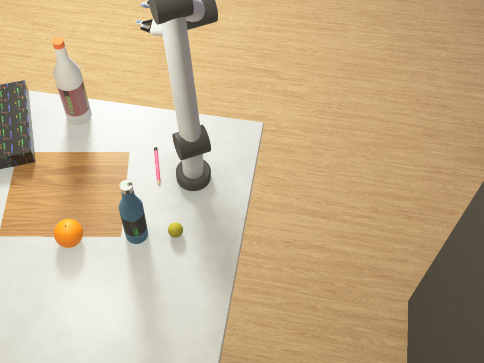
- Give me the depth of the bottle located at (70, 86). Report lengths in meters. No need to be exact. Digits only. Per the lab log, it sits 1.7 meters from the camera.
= 1.7
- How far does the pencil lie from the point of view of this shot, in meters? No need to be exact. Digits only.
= 1.7
